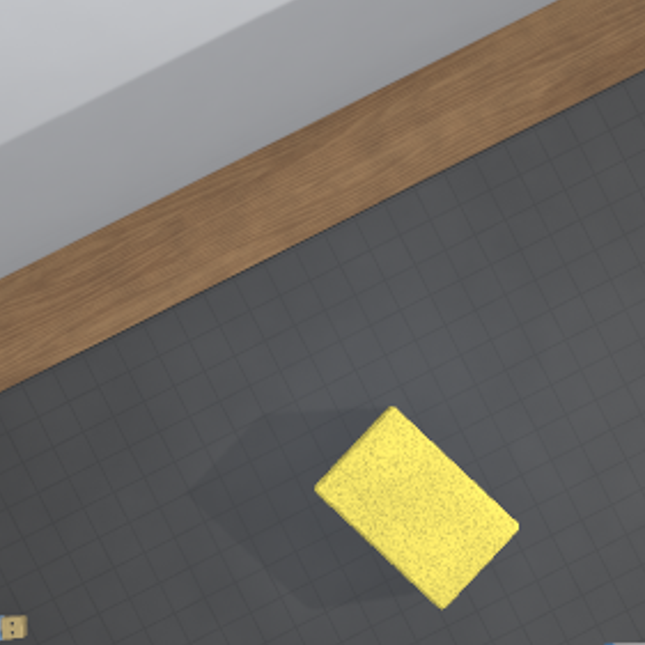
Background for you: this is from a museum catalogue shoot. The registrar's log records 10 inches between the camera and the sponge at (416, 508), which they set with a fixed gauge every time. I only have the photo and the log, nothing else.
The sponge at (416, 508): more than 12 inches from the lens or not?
Nope
